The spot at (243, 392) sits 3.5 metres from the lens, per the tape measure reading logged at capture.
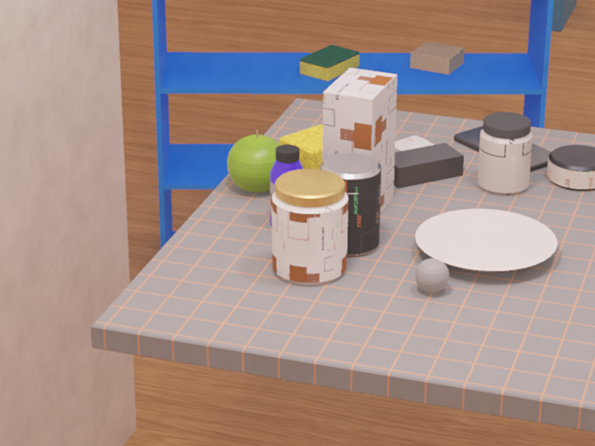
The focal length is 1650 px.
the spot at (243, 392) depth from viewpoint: 3.5 metres.
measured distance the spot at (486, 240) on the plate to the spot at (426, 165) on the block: 0.2 metres.
